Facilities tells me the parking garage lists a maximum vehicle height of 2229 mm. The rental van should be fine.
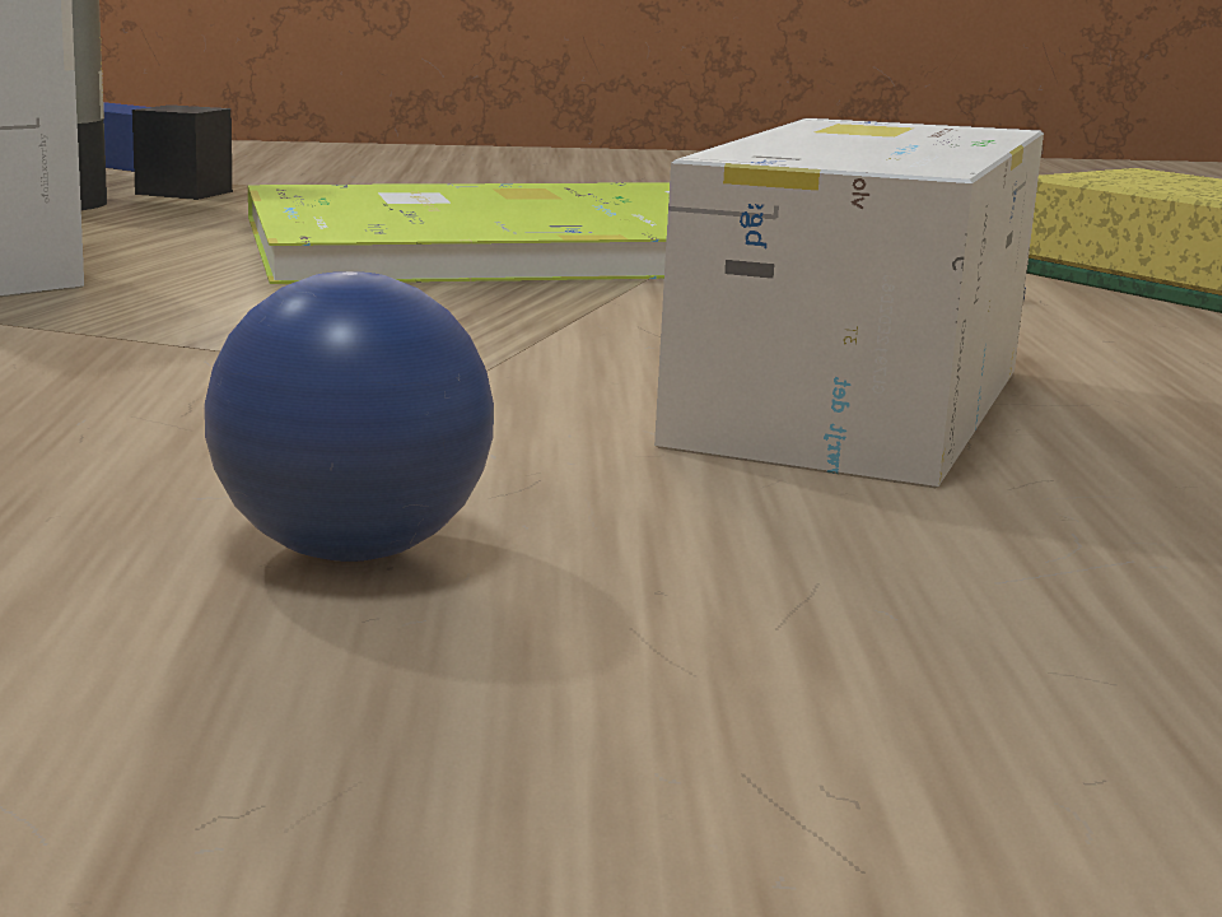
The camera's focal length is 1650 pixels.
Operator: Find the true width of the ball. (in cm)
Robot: 5.4 centimeters
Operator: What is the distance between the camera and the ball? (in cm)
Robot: 29.7 centimeters
